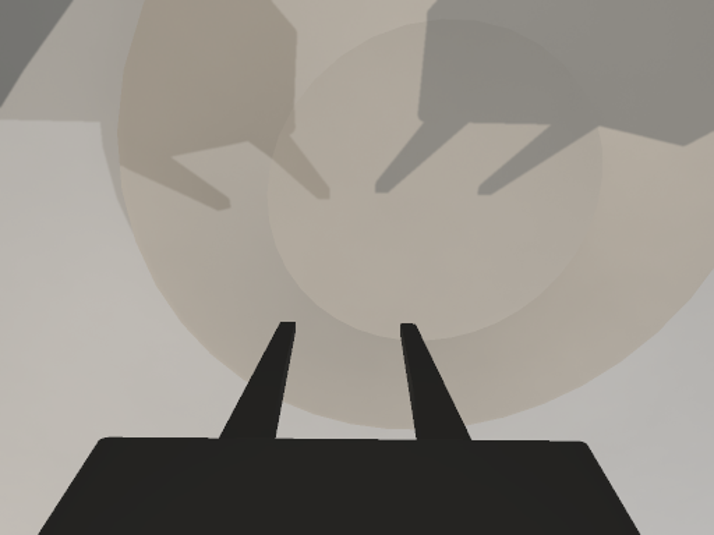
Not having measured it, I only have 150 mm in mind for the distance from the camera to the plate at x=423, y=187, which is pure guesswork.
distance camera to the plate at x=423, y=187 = 174 mm
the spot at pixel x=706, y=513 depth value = 312 mm
